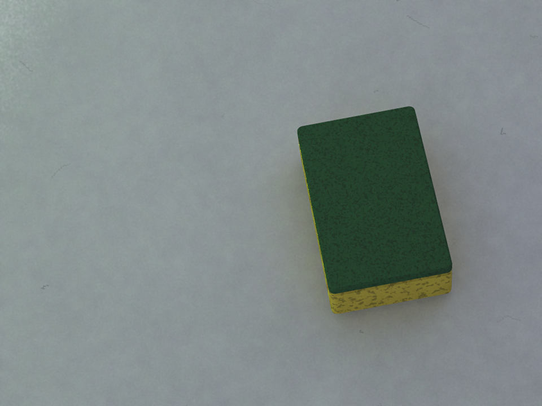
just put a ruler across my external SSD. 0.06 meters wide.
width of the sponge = 0.07 meters.
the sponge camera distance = 0.85 meters.
